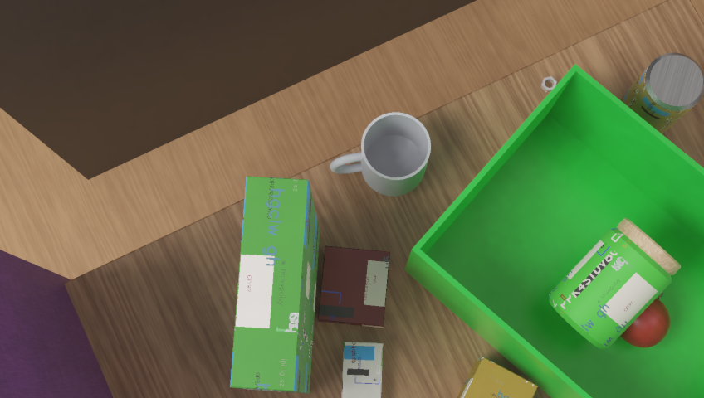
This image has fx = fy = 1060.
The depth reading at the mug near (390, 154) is 125.3 centimetres.
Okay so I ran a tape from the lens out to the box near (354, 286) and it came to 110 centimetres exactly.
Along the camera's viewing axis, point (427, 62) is 179.4 centimetres out.
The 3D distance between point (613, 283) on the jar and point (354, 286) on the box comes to 26.4 centimetres.
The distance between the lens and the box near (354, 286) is 110 centimetres.
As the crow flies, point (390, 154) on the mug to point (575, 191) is 20.3 centimetres.
